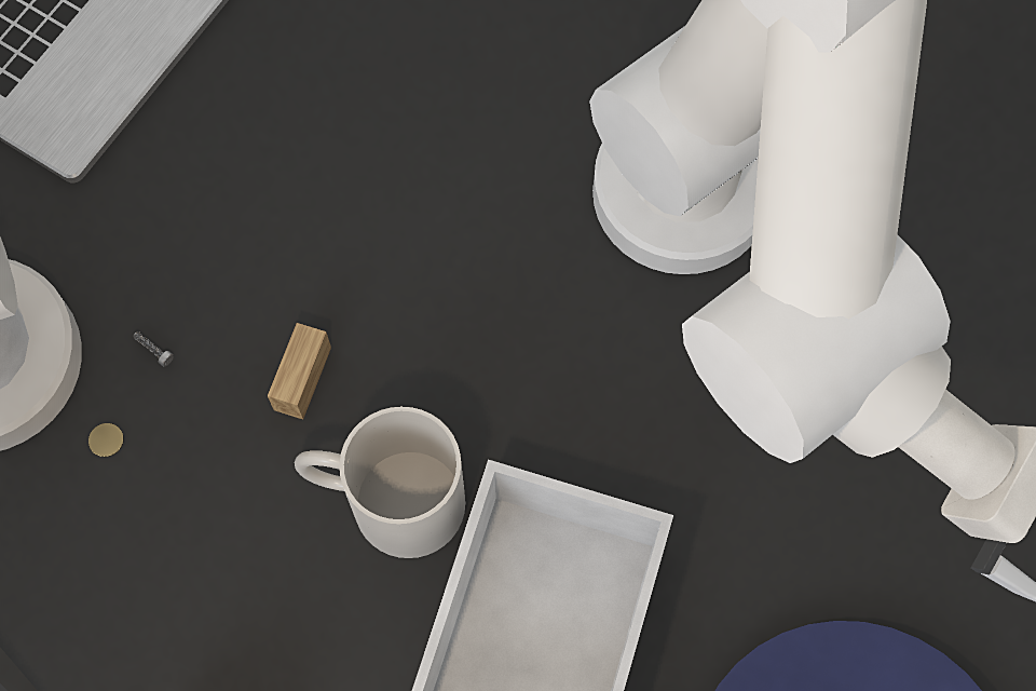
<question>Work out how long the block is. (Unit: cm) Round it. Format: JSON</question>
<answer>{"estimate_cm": 6}</answer>
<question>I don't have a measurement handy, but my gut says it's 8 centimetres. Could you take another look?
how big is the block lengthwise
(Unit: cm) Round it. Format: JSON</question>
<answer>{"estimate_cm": 6}</answer>
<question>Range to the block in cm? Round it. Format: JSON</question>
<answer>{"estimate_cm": 112}</answer>
